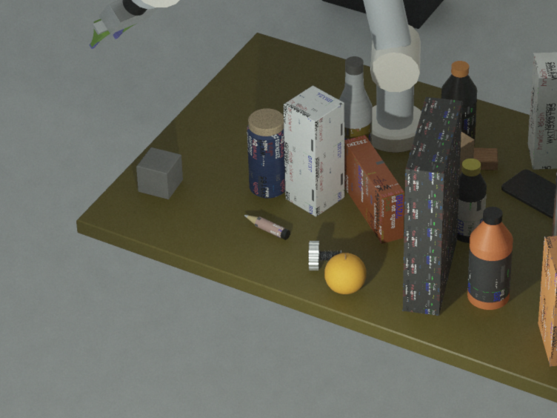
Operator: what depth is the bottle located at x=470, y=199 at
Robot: roughly 11.3 ft
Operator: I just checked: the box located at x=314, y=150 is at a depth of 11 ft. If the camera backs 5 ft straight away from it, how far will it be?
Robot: 16 ft
